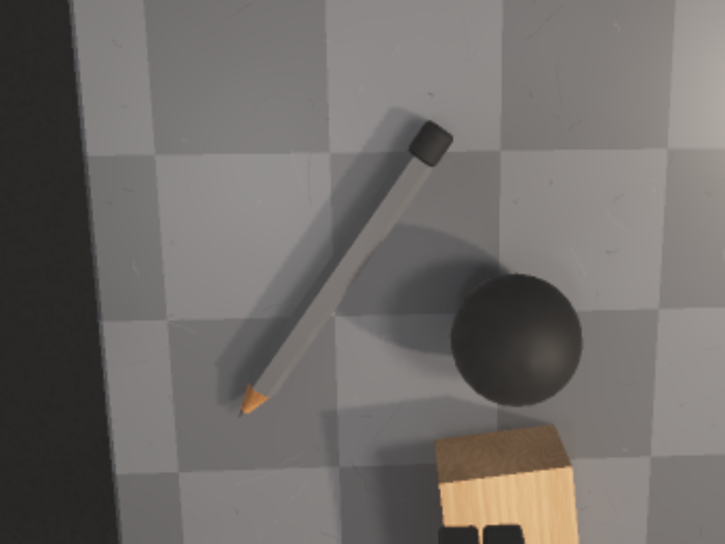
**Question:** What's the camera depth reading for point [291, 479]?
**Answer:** 285 millimetres

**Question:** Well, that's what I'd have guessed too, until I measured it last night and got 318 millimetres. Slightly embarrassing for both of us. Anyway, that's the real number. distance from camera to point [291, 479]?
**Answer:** 318 millimetres

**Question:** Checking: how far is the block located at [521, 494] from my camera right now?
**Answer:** 283 millimetres

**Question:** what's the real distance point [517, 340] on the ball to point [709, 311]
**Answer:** 90 millimetres

